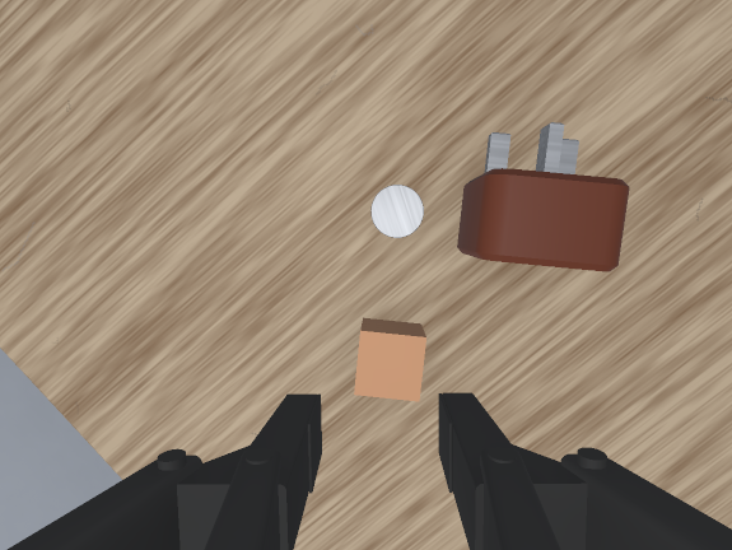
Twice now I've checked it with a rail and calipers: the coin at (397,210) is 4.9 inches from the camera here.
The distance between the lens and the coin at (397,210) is 4.9 inches.
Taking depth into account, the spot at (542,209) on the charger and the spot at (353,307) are 2.3 inches apart.
